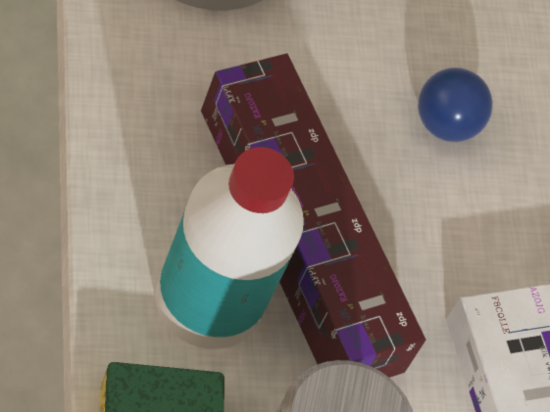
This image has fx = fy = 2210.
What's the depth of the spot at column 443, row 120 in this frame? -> ~124.8cm
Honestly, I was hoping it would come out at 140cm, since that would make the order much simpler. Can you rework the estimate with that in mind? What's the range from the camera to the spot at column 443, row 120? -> ~124.8cm
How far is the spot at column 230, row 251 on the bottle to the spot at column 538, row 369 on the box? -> ~19.7cm
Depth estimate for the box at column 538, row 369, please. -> ~118.4cm
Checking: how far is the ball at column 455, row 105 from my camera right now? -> ~124.4cm
